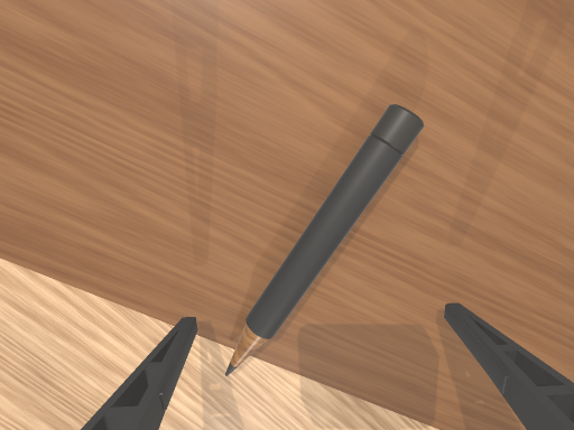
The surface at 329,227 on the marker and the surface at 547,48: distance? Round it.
11 cm.
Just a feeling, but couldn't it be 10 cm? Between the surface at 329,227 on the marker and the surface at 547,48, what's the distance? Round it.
11 cm.
